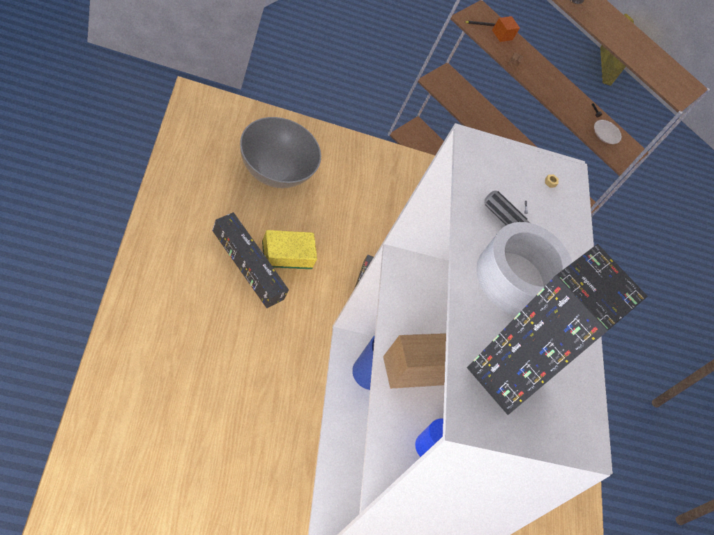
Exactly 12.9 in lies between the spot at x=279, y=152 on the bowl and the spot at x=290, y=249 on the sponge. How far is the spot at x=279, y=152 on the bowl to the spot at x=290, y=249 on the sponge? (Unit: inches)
12.9 in

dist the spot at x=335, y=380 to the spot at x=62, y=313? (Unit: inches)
51.4 in

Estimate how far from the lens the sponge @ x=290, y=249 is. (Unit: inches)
80 in

